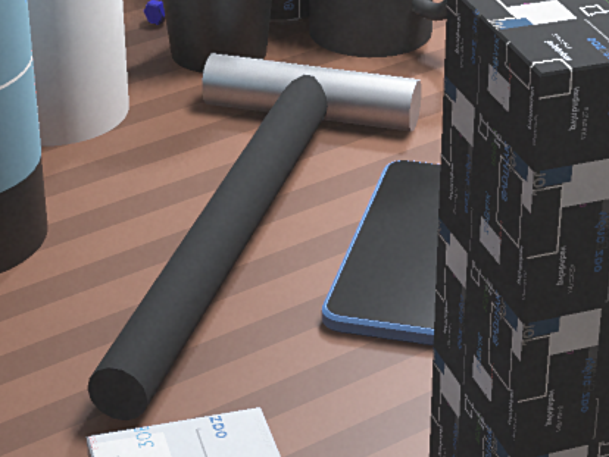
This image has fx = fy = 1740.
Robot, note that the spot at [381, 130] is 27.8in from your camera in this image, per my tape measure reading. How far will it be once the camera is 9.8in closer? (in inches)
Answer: 18
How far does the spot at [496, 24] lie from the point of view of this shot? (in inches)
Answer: 16.5
